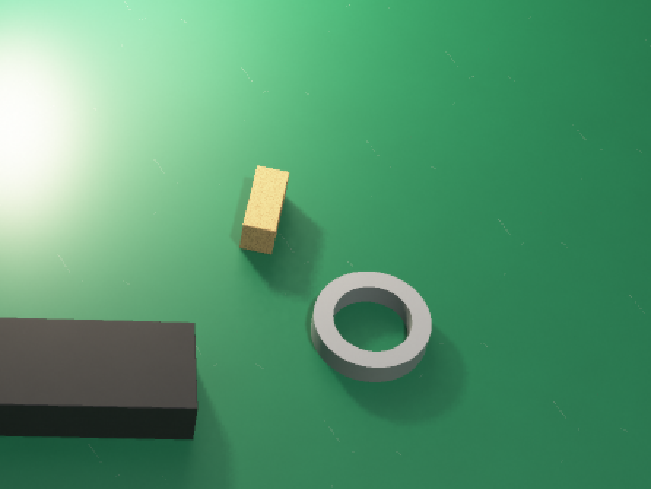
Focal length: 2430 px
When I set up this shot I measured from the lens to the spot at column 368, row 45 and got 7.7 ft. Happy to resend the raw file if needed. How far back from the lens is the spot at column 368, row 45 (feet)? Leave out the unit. 7.7
